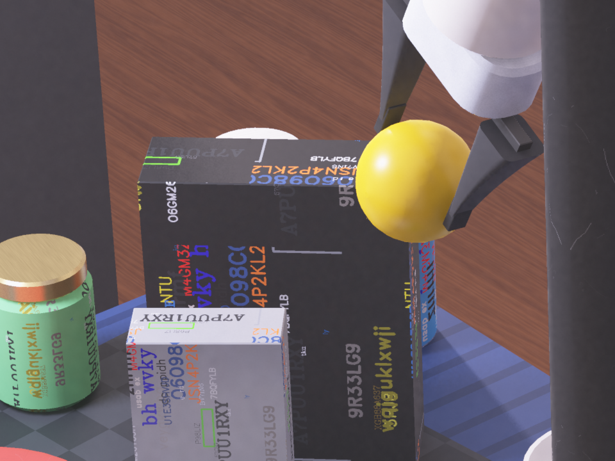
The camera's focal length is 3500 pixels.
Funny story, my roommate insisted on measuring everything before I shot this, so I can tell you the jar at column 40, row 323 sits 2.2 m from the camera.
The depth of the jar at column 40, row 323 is 2.2 m.
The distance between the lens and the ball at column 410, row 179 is 1.9 m.
